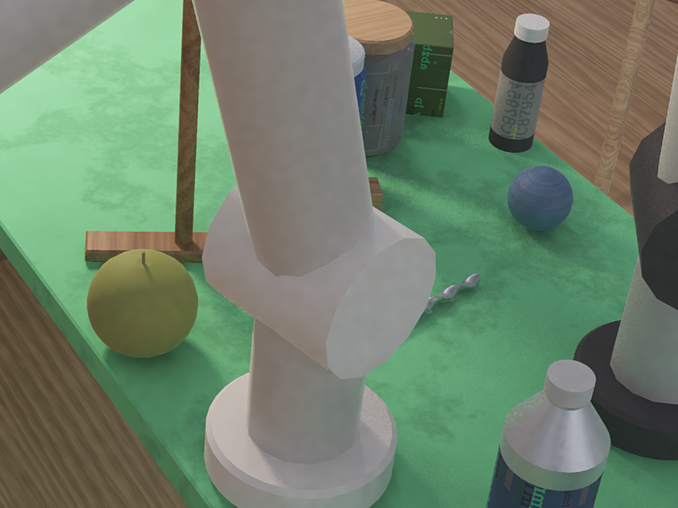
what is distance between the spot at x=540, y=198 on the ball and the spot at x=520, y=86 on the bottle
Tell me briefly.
About 5.5 inches.
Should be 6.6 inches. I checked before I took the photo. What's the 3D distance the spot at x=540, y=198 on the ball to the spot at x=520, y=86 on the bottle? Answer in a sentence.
It's 6.6 inches, as stated.
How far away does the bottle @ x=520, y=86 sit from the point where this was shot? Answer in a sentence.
The depth is 65.8 inches.
